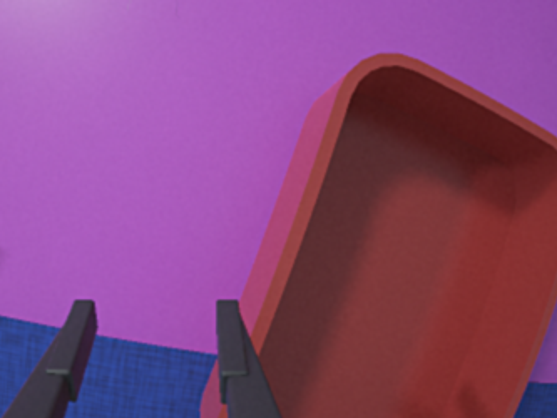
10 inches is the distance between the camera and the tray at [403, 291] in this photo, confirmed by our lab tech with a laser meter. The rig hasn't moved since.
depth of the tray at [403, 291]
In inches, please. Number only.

10

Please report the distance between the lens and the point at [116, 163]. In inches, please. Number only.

9.2

